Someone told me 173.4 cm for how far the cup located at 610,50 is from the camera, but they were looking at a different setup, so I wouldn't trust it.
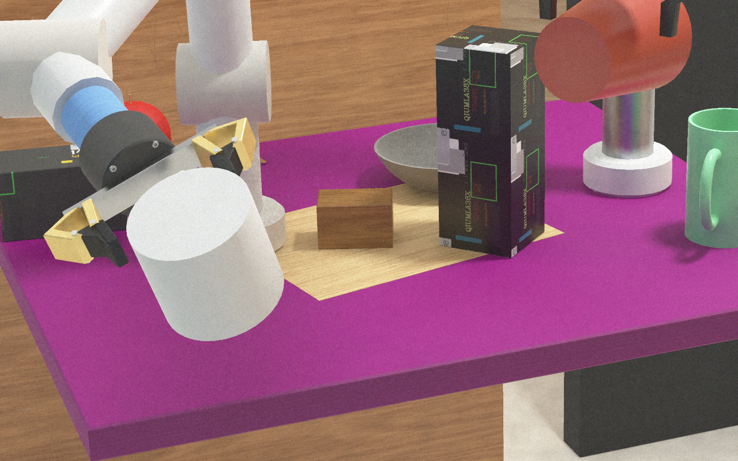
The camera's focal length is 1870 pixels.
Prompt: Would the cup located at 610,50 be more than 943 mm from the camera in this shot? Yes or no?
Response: Yes.

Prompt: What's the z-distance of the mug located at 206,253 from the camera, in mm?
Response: 1194 mm.

